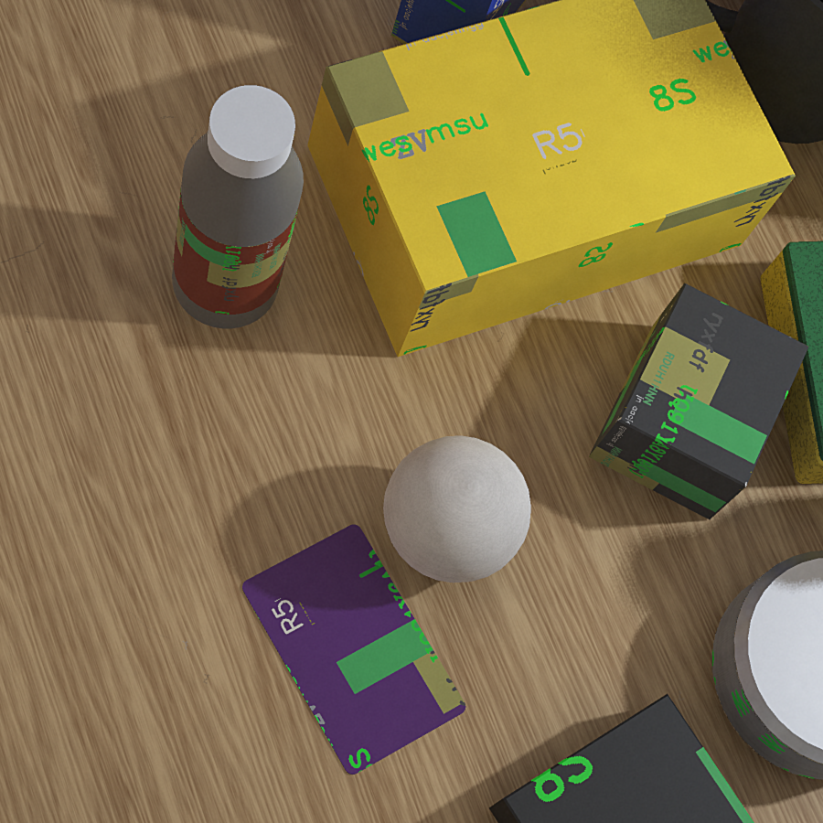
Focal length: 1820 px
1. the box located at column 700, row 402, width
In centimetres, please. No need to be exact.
6
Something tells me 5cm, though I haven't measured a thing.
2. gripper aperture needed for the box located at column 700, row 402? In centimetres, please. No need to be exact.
6
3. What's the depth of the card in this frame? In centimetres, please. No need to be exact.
71
